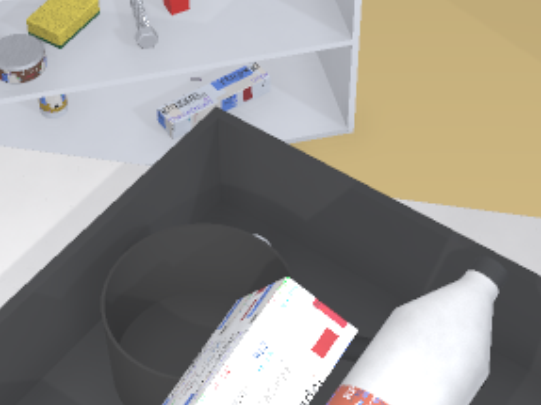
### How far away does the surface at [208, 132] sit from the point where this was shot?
1347 millimeters.

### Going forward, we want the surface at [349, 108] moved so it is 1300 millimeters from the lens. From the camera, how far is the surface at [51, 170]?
The camera is 1468 millimeters from the surface at [51, 170].

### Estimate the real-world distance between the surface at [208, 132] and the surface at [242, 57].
About 904 millimeters, straight-line.

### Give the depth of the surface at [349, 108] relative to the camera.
Roughly 2380 millimeters from the viewpoint.

